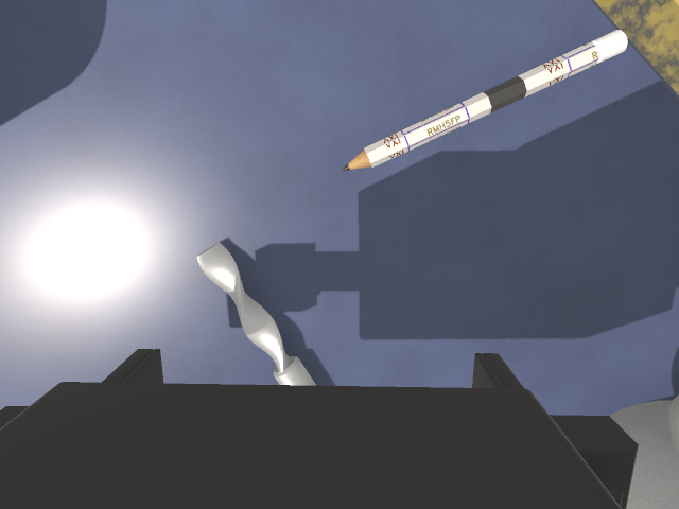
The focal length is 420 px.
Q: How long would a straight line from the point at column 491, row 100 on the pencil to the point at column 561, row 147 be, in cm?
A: 3.4 centimeters
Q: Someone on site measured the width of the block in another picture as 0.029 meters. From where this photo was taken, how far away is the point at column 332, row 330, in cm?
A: 17 centimeters
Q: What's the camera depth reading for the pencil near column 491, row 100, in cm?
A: 14.1 centimeters
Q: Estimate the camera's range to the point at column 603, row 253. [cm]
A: 16.2 centimeters
